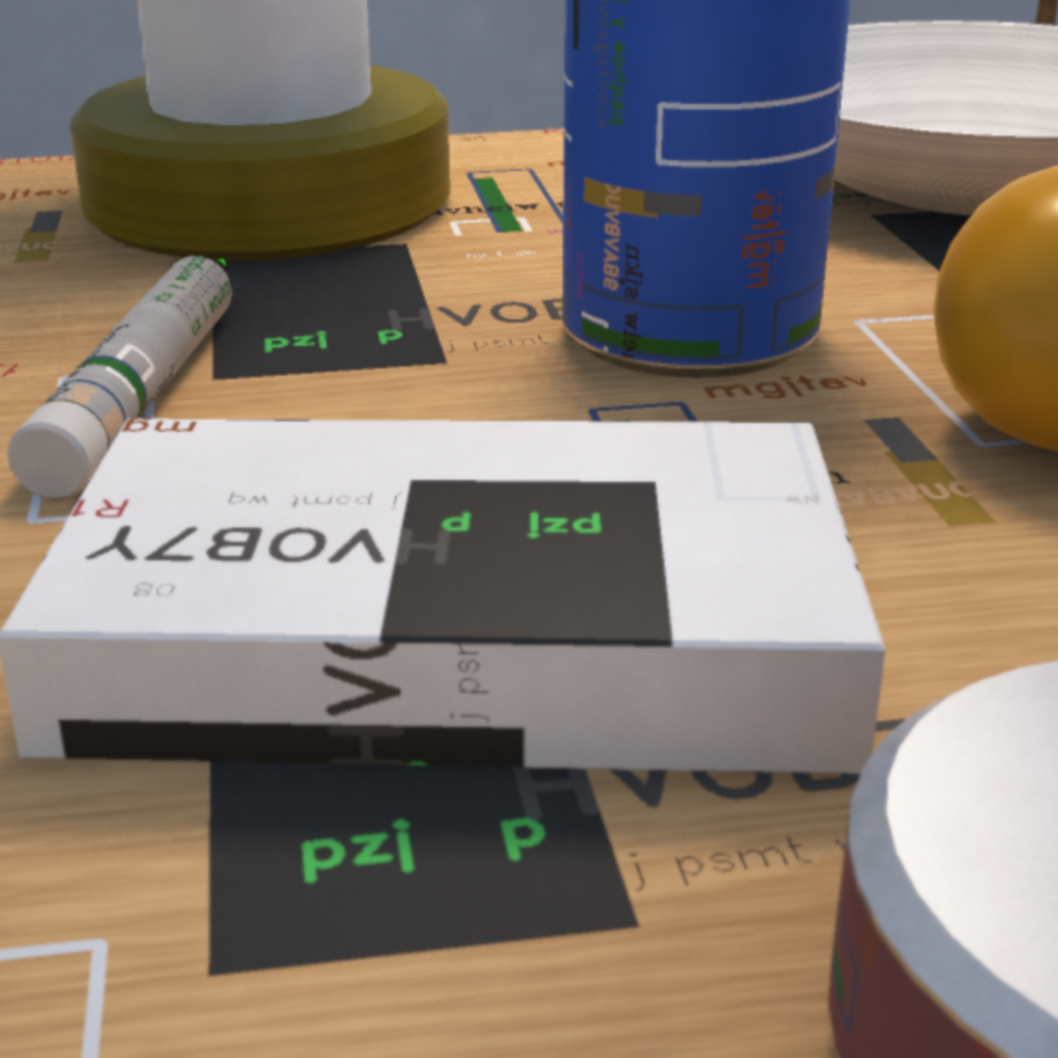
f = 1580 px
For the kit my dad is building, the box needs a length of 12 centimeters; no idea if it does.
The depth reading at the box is 24.6 centimeters.
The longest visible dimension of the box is 13.3 centimeters.
